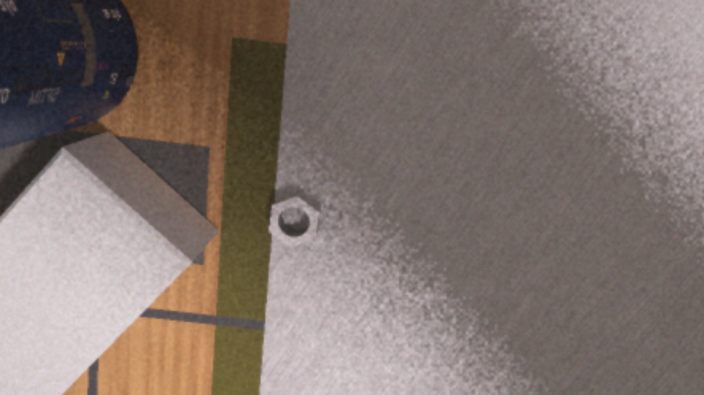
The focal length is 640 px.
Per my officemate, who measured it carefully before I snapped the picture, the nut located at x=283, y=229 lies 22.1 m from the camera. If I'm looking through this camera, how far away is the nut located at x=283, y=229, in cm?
22.1 m can't be right. It looks like about 22.1 centimetres.
